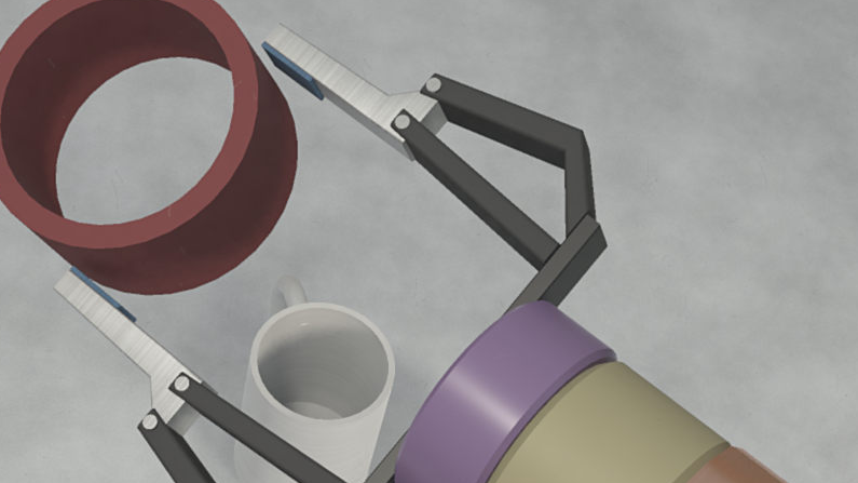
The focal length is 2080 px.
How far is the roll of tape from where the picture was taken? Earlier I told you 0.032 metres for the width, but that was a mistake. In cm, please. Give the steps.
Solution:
Real size: about 10.2 cm
Edge pixels: (19, 26), (265, 239)
Size in pixels = sqrt((265 - 19)^2 + (239 - 26)^2) = 325 px
Depth = focal length * real size / size in pixels = 2080 * 10.2 / 325 = 65.3 cm
